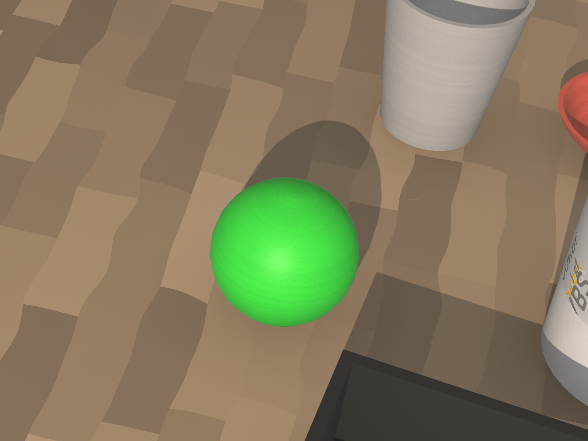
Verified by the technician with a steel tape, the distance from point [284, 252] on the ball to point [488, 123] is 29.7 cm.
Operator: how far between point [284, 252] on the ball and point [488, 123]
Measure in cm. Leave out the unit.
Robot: 29.7
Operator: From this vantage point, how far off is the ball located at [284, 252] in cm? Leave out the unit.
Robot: 88.4
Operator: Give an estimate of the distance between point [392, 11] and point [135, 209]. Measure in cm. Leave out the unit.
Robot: 21.5
